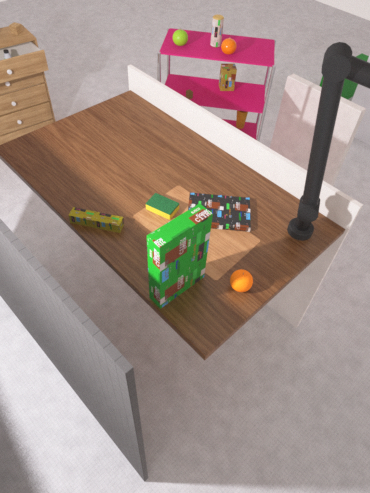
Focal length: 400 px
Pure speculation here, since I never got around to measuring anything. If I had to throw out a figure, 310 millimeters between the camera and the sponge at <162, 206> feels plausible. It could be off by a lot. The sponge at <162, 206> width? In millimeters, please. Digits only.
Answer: 76
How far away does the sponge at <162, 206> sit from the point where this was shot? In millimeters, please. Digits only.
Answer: 1532
